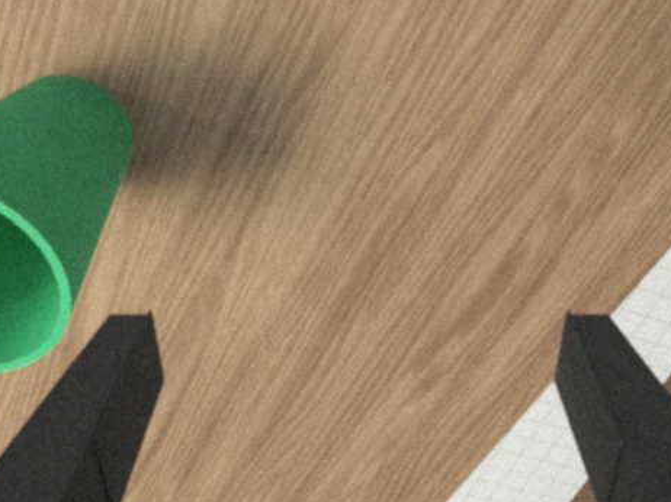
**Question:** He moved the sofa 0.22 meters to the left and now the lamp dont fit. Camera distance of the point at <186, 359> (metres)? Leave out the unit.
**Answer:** 0.373

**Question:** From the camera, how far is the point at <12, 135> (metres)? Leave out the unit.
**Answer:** 0.225

